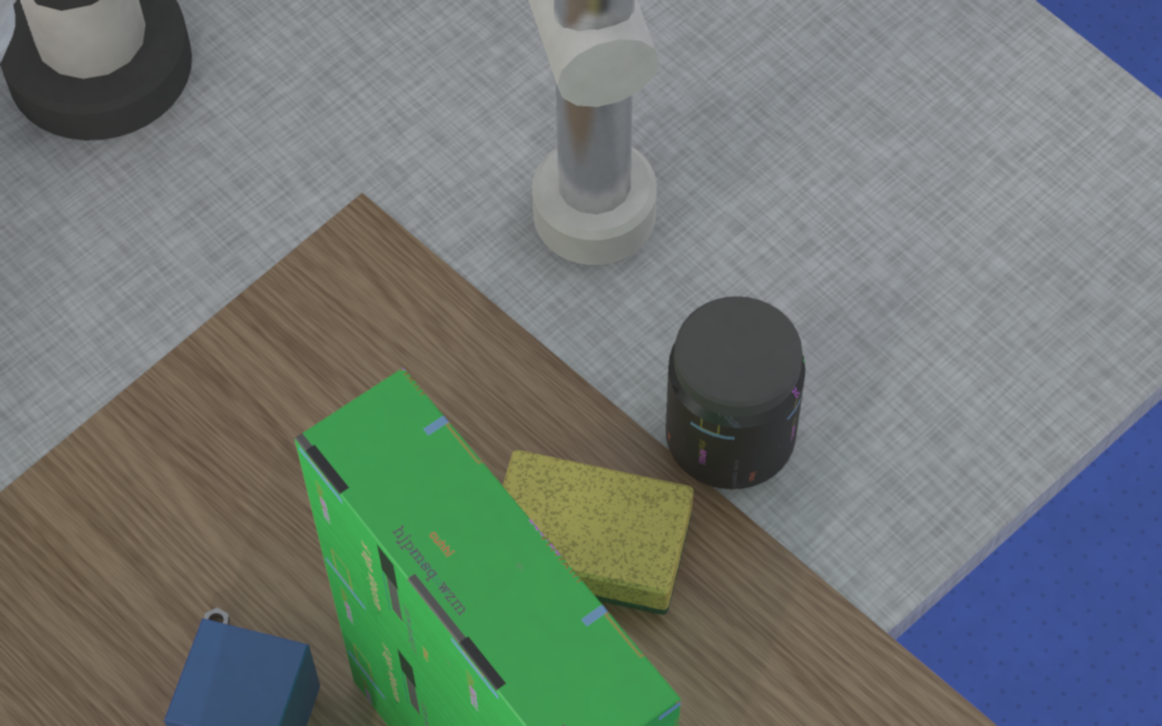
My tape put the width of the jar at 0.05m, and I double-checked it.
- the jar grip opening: 0.05m
